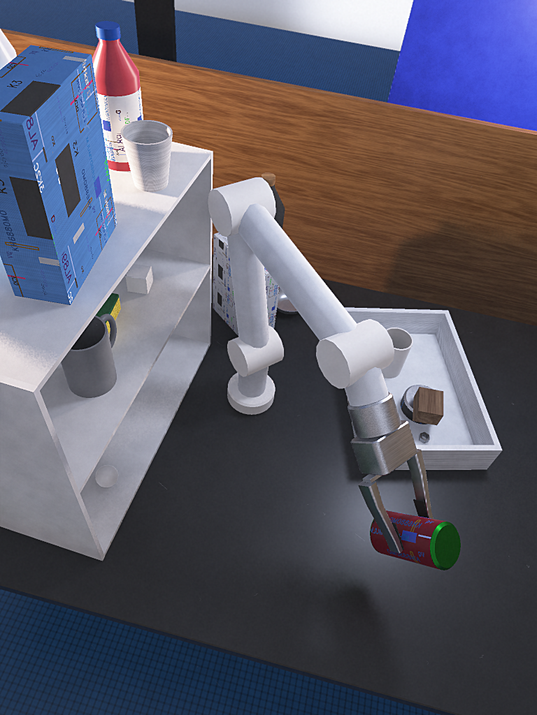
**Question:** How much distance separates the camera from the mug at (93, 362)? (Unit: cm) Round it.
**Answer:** 75 centimetres.

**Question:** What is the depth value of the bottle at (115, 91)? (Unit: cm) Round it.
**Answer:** 72 centimetres.

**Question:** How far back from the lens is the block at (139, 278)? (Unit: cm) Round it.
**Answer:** 94 centimetres.

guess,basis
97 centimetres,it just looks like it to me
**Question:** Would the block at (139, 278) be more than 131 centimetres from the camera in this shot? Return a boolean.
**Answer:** False

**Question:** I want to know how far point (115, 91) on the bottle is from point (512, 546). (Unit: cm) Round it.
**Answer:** 99 centimetres.

